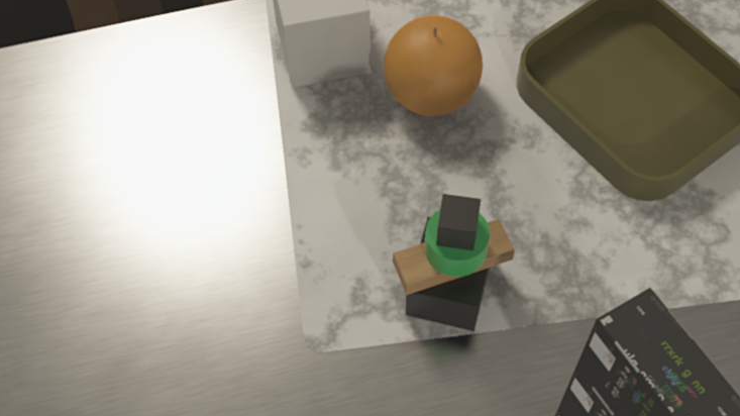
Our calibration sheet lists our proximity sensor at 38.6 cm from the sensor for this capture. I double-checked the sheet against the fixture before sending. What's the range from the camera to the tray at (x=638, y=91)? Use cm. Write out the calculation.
True size ≈ 17.4 cm
Opposite edges: (563, 18), (715, 160)
Size in pixels = √((715 − 563)² + (160 − 18)²) = 208 px
Focal length ≈ 1050 px
Distance = focal length × true size ÷ size in pixels = 1050 × 17.4 ÷ 208 = 87.8 cm
